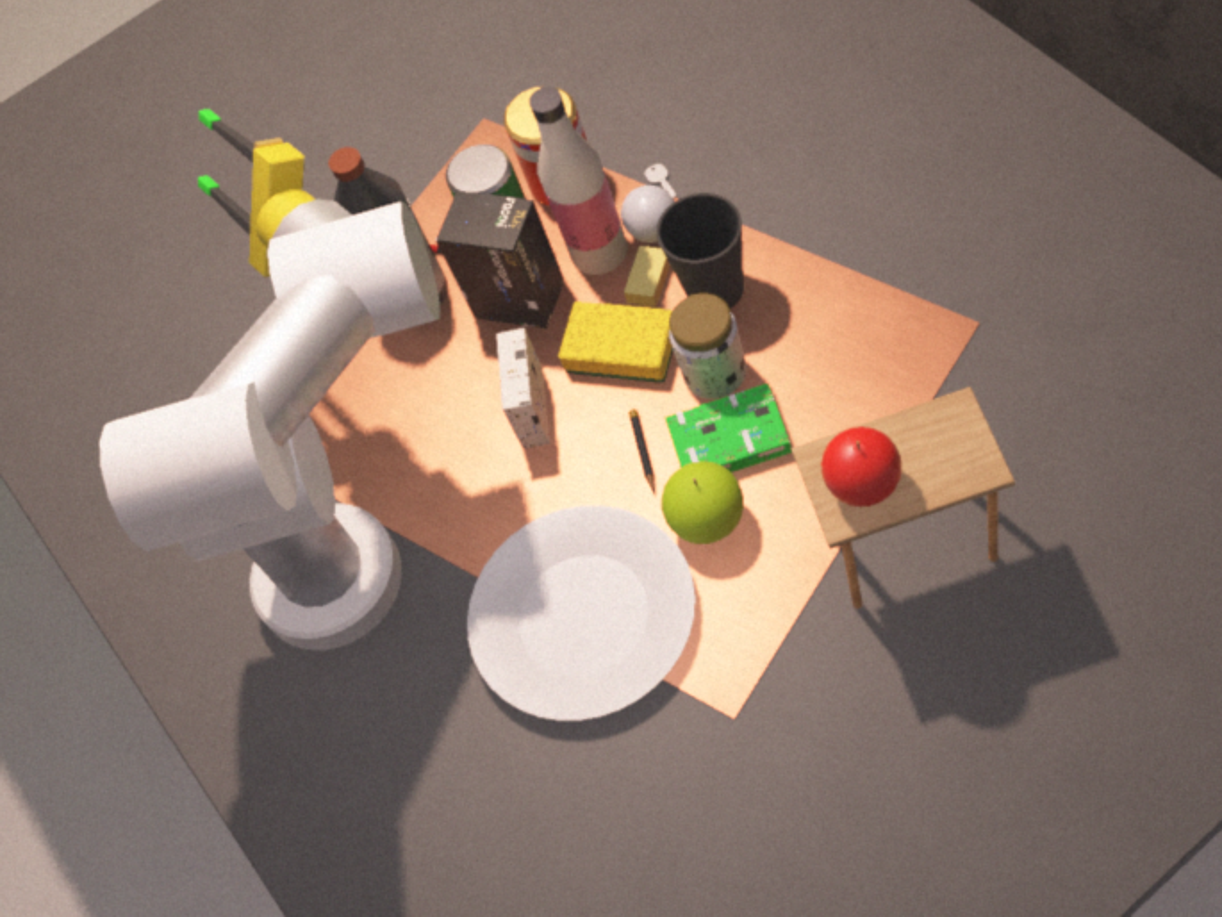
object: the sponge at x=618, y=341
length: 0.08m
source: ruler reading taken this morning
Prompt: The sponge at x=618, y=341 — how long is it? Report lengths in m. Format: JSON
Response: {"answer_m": 0.08}

